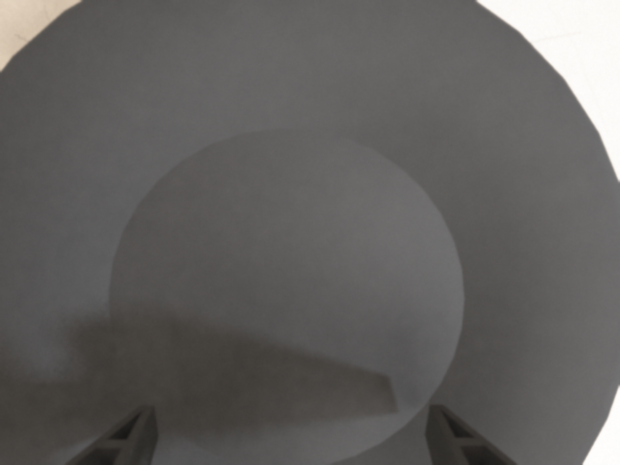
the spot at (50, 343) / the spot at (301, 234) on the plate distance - 7.4cm
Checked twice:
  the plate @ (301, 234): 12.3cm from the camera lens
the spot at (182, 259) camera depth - 12.3cm
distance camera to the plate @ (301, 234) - 12.3cm
